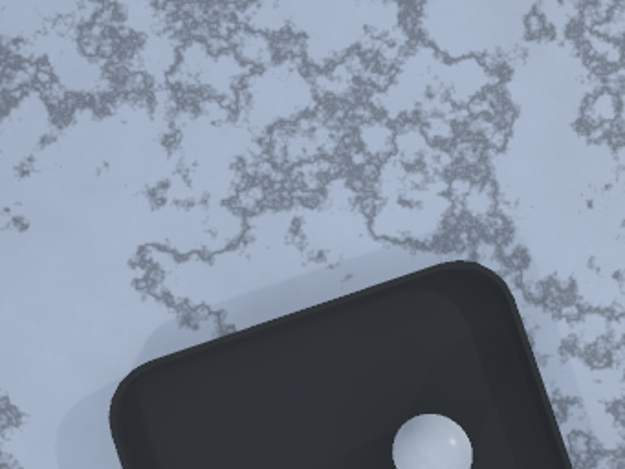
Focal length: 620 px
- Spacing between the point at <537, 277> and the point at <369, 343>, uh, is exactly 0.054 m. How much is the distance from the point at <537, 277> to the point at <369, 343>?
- 0.054 m
